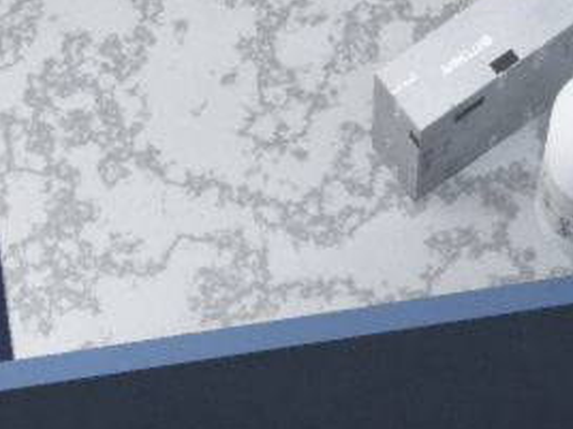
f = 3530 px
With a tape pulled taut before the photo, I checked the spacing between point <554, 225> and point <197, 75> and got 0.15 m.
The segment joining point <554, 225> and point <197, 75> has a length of 0.15 m.
